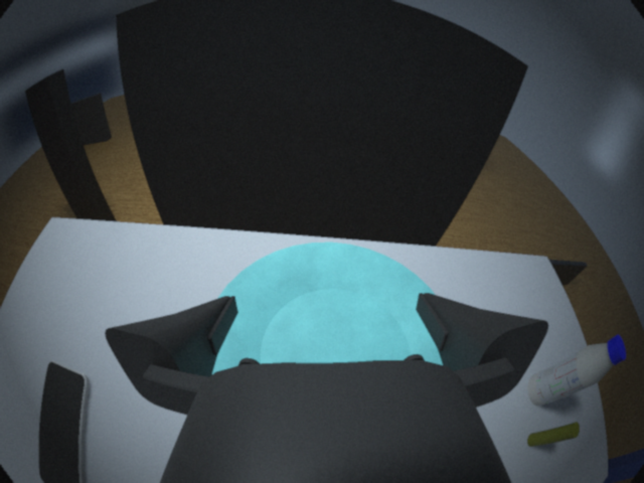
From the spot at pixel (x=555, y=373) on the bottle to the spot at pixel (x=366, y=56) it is 0.63 m.
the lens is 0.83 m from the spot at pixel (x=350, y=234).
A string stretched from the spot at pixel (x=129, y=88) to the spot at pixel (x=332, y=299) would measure 0.7 m.
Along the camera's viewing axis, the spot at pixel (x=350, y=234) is 0.83 m out.
